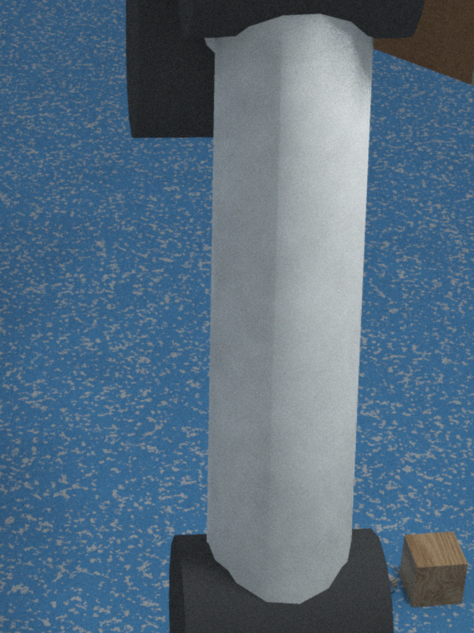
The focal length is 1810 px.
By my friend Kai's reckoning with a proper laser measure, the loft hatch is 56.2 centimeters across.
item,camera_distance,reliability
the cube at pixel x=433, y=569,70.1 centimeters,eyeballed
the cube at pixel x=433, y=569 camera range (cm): 121.6
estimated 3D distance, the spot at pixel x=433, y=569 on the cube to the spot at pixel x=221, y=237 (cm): 38.9
